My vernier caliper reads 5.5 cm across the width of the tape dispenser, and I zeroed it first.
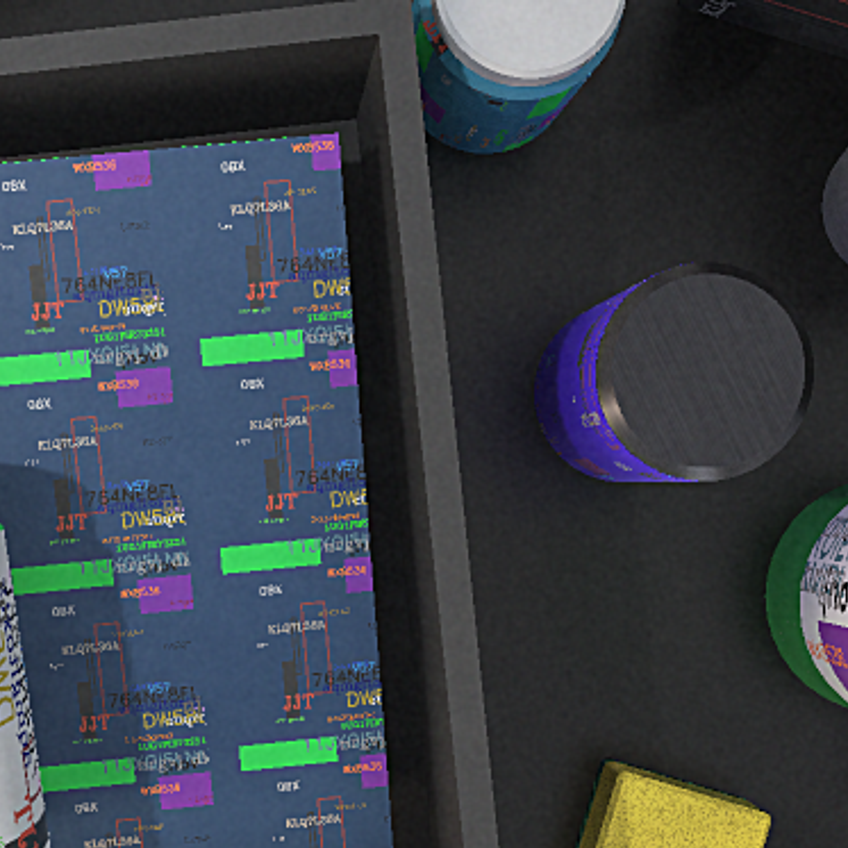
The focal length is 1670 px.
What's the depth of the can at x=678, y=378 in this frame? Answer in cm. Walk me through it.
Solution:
True size ≈ 6.4 cm
Edges: (674, 267), (674, 480)
Size in pixels = 480 − 267 = 213 px
Depth = focal length × true size ÷ size in pixels = 1670 × 6.4 ÷ 213 = 50.2 cm
